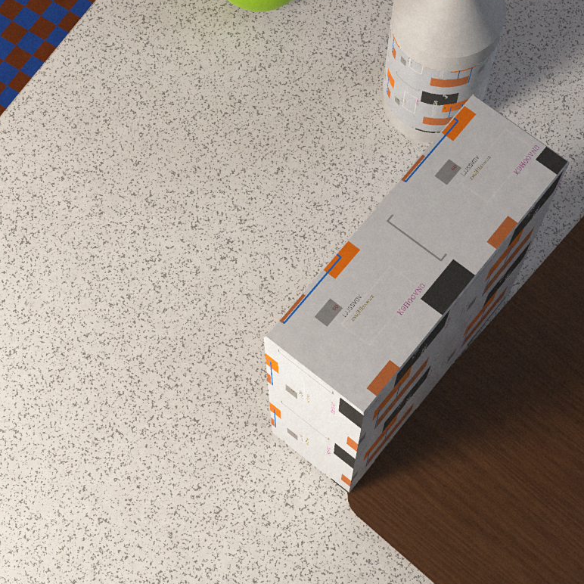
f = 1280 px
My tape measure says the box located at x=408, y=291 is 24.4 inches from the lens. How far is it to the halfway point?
12.2 inches
